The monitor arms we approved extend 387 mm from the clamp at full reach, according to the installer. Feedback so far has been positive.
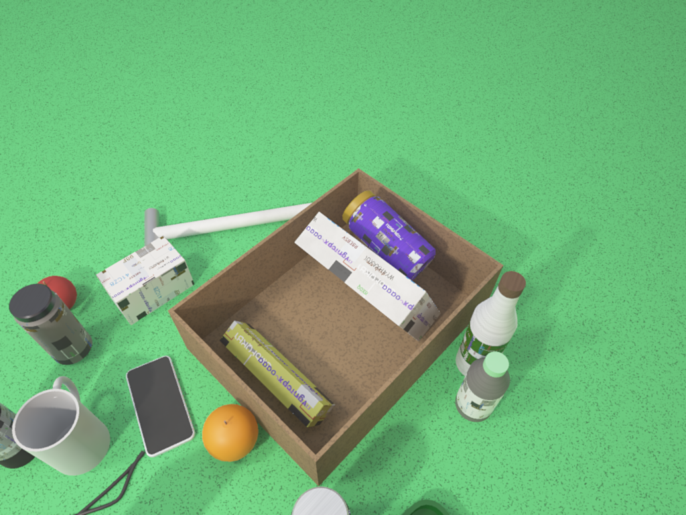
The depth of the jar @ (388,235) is 805 mm.
